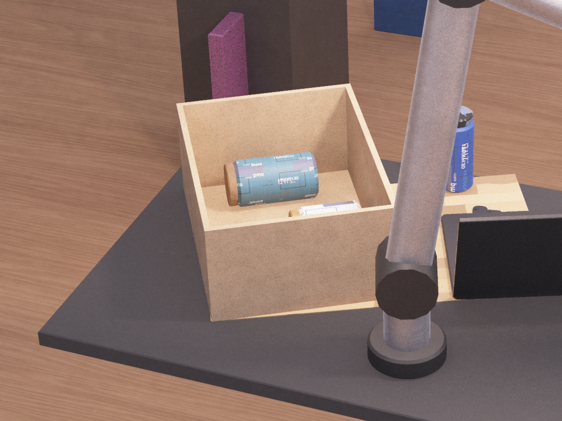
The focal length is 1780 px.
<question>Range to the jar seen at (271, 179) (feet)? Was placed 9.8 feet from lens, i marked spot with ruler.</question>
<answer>9.8 feet</answer>
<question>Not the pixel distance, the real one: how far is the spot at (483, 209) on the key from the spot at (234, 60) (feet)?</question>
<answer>Approx. 4.5 feet</answer>
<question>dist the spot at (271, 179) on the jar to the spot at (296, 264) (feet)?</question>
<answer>Approx. 1 foot</answer>
